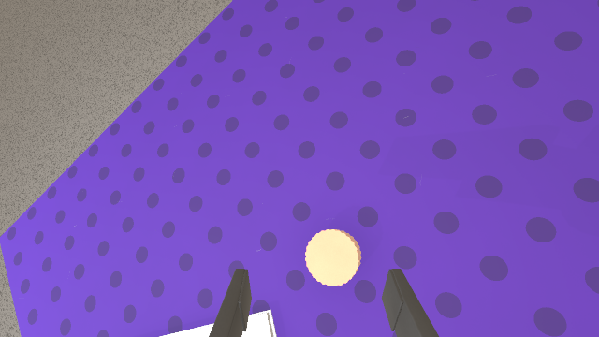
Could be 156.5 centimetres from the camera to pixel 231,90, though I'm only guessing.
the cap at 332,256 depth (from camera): 18.7 centimetres
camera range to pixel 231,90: 27.9 centimetres
